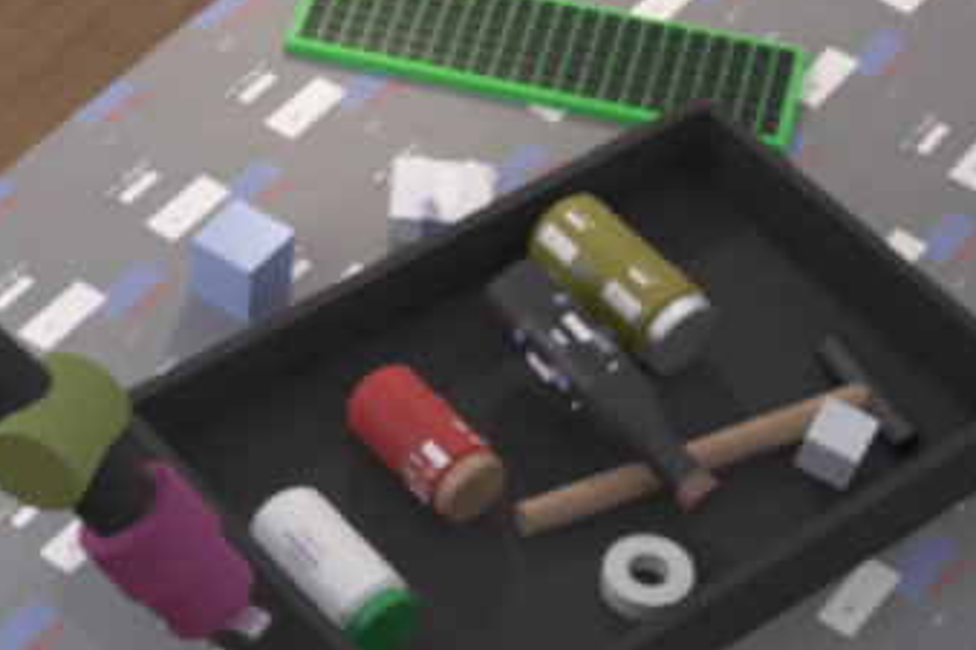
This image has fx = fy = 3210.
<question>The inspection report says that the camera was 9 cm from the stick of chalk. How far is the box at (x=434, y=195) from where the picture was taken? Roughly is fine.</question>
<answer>About 261 cm</answer>
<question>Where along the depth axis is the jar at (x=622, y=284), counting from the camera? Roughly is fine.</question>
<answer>About 249 cm</answer>
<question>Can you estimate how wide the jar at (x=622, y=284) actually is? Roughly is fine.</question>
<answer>About 7 cm</answer>
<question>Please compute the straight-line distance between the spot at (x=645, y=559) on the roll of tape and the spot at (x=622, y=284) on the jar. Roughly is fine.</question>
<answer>About 24 cm</answer>
